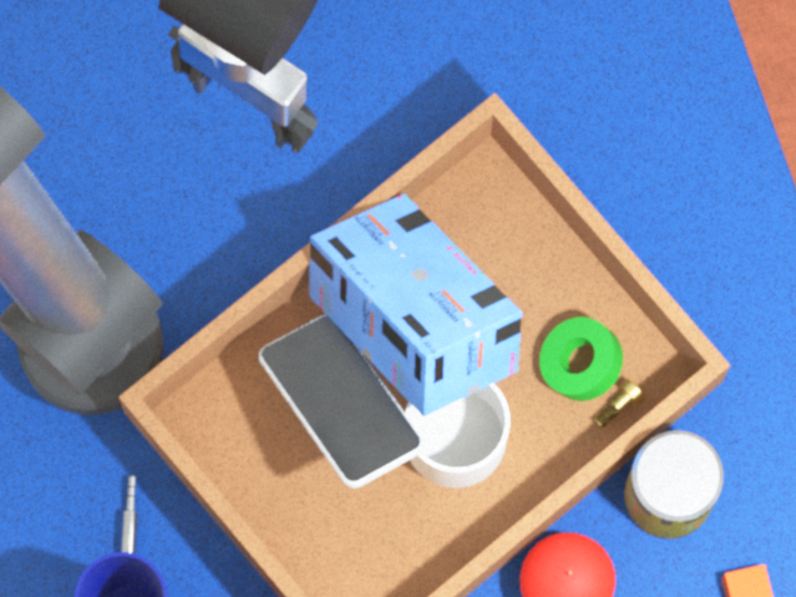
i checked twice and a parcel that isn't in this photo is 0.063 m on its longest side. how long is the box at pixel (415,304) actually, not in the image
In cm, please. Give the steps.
Distance from the camera ≈ 322.9 cm
Edge pixels: (339, 224), (490, 383)
Size in the image = √((490 - 339)² + (383 - 224)²) = 219 px
Focal length ≈ 3980 px
Physical size = distance from the camera · size in the image / focal length = 322.9 · 219 / 3980 = 17.8 cm
